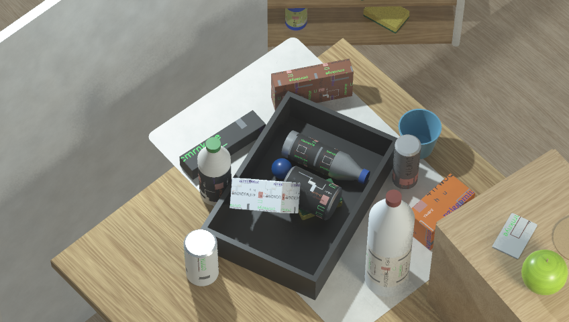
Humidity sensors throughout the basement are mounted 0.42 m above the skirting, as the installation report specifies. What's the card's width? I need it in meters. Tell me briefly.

Approximately 0.05 m.

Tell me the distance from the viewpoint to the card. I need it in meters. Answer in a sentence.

Its depth is about 3.69 m.

